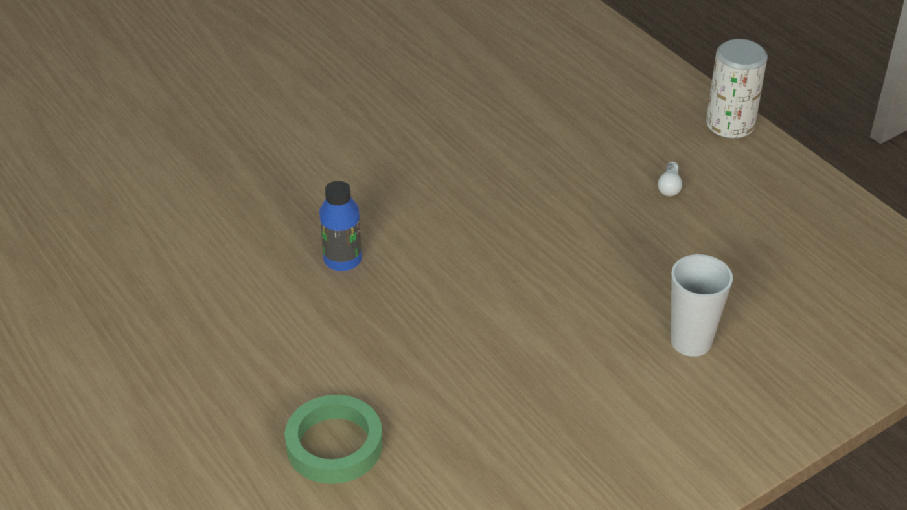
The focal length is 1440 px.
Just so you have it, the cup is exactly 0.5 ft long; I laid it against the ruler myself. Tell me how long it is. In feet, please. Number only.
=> 0.5
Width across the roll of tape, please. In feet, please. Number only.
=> 0.4
